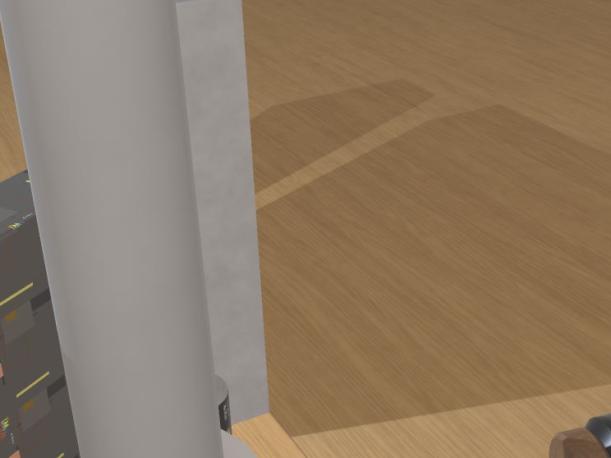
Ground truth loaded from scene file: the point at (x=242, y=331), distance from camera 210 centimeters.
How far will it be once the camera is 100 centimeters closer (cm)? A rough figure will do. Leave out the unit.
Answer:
110
